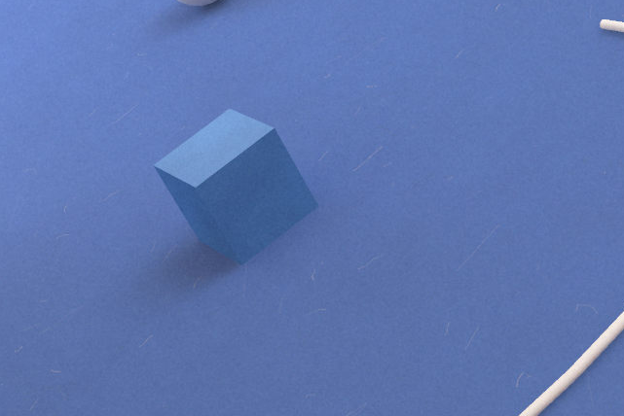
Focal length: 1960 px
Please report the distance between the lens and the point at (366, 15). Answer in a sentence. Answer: I'd estimate 102.8 cm.
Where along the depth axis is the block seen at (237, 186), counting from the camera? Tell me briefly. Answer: 86.1 cm from the camera.
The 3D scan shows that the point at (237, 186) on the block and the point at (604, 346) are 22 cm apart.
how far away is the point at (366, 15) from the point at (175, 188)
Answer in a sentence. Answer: I get 19.4 cm.
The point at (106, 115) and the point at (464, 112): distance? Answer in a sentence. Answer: It comes to 26 cm.
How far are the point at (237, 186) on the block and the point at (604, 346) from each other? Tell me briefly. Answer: 22 cm
